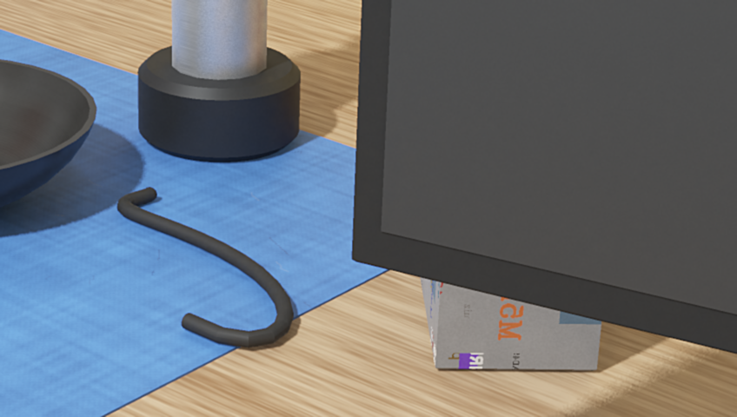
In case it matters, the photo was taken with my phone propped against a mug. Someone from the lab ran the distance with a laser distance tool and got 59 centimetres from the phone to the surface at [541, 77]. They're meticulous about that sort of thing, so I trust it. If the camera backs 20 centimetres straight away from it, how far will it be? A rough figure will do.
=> 79 centimetres.
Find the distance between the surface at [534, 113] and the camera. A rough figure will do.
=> 60 centimetres.
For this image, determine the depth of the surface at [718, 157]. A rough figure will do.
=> 57 centimetres.
